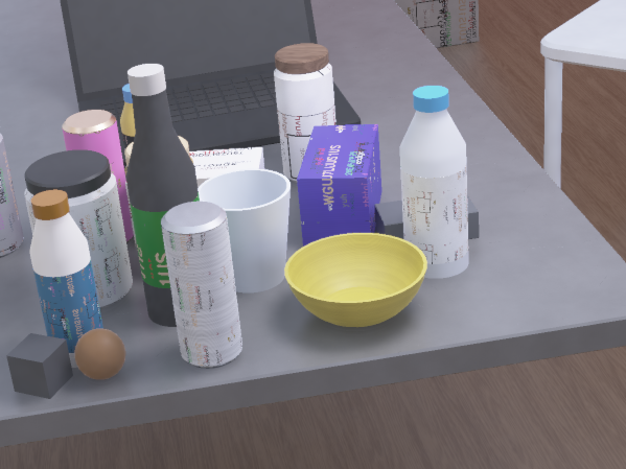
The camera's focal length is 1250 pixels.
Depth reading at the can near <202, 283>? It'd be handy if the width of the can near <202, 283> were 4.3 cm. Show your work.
Actual size ≈ 5.2 cm
Opposite edges: (172, 289), (235, 280)
Apparent size = √((235 - 172)² + (289 - 280)²) = 64 px
Depth = focal length · actual size / apparent size = 1250 · 5.2 / 64 = 101.6 cm
